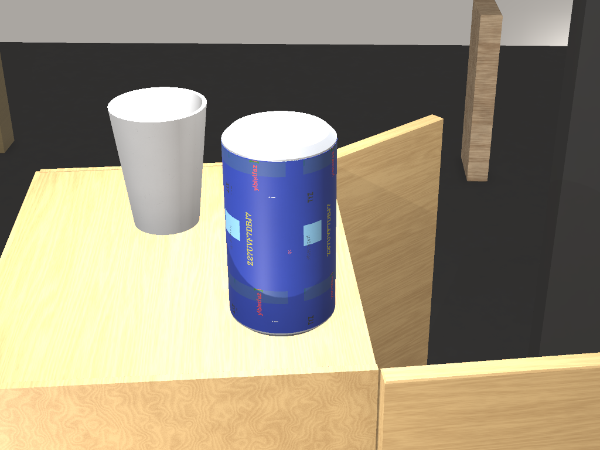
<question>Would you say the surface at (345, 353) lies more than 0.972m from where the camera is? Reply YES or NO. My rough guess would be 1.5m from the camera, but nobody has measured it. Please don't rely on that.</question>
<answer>NO</answer>
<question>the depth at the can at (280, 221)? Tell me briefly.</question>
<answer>Its depth is about 0.531m.</answer>
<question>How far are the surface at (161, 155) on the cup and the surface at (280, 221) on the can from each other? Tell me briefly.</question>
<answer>It's about 0.151m.</answer>
